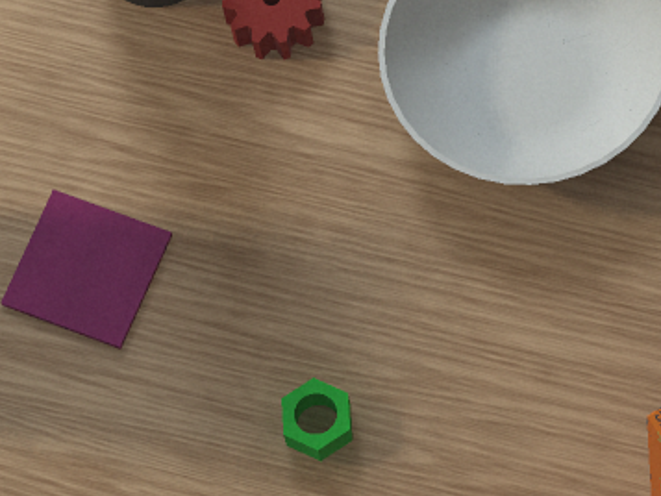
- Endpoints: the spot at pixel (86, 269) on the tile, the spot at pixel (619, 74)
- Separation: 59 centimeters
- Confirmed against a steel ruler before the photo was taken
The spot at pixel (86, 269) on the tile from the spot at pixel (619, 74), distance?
59 centimeters
